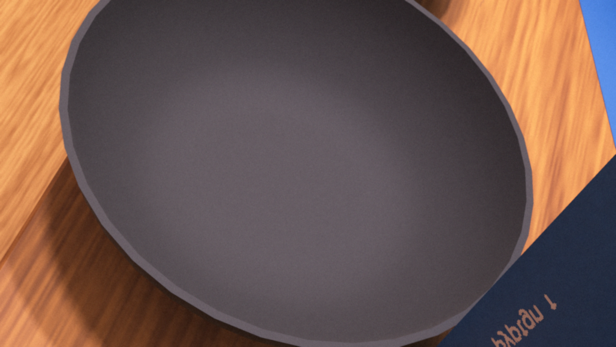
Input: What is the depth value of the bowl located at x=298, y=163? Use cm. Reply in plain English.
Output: The camera sees the bowl located at x=298, y=163 at a depth of 43.1 cm.
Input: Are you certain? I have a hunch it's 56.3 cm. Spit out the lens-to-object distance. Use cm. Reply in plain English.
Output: The camera sees the bowl located at x=298, y=163 at a depth of 43.1 cm.
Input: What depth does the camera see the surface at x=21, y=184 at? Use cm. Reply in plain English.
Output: Seen from the camera, the surface at x=21, y=184 lies at a depth of 114.3 cm.
